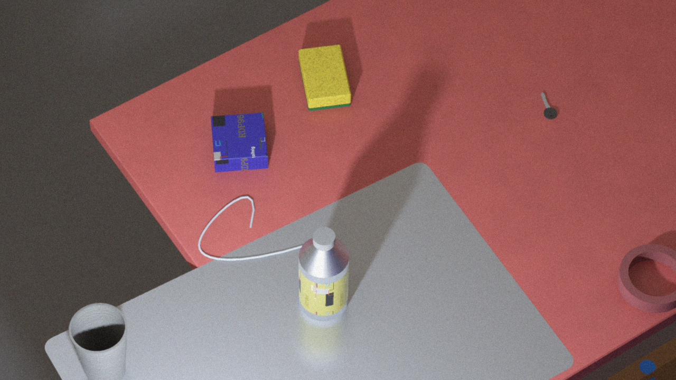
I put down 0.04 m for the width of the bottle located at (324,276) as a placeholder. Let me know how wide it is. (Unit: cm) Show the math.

Depth ≈ 260.7 cm
Opposite edges: (299, 274), (348, 274)
Size in the image = 348 - 299 = 49 px
Focal length ≈ 1910 px
Real size = depth × size in the image / focal length = 260.7 × 49 / 1910 = 6.7 cm
